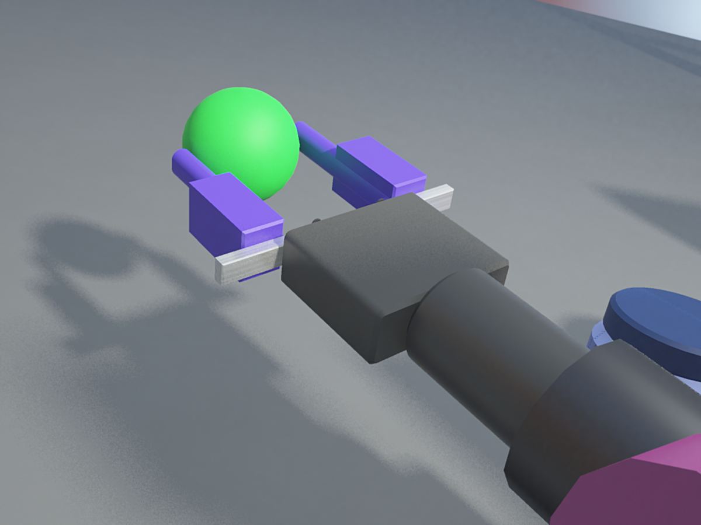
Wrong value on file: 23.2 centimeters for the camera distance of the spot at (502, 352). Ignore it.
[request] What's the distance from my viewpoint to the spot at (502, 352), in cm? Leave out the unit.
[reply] 28.5
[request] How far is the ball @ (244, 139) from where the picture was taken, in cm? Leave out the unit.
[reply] 38.8
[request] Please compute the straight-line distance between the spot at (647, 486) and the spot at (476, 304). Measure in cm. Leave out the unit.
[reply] 9.5
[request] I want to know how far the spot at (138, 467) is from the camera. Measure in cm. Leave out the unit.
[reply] 37.3
